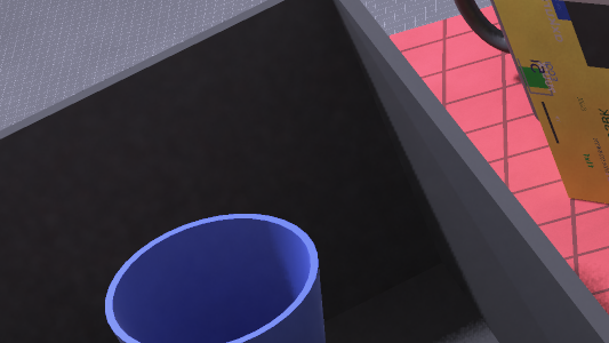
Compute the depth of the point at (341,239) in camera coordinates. Roughly 134.1 centimetres.
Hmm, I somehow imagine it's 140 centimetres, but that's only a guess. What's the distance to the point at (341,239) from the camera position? Roughly 134.1 centimetres.
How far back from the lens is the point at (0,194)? Roughly 127.8 centimetres.
